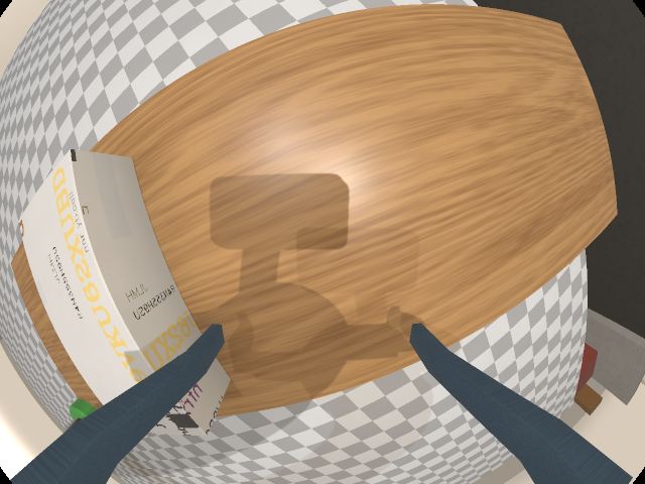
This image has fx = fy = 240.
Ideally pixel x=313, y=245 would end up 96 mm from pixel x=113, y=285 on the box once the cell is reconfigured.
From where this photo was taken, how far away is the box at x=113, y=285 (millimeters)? approx. 74 mm
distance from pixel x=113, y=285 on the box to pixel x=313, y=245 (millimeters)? approx. 95 mm
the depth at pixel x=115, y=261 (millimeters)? approx. 79 mm
